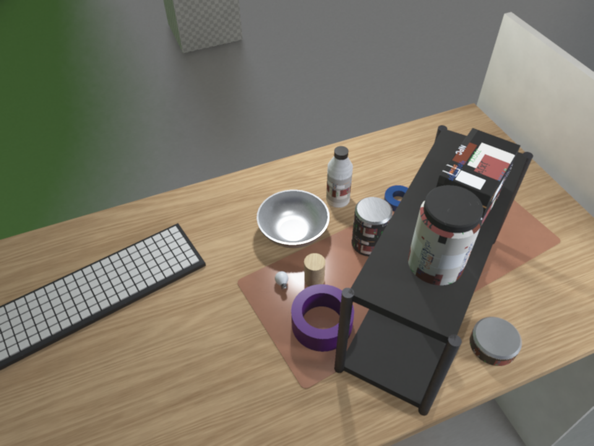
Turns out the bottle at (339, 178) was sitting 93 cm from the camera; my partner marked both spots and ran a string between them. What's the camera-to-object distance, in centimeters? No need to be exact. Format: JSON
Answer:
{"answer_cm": 93}
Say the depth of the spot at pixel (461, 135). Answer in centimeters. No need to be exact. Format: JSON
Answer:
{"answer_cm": 81}
